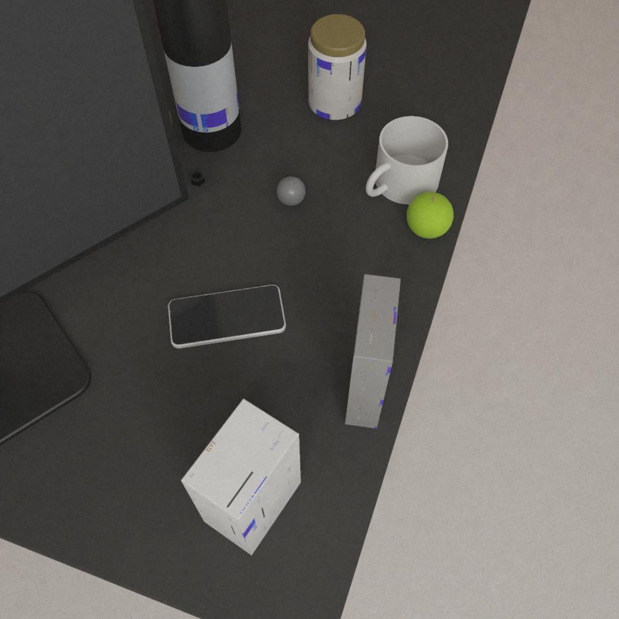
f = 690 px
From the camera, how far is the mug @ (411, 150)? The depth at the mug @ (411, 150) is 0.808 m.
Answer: 0.808 m, going by the figure you gave.
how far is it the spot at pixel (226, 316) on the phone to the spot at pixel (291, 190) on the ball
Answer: I get 0.161 m.
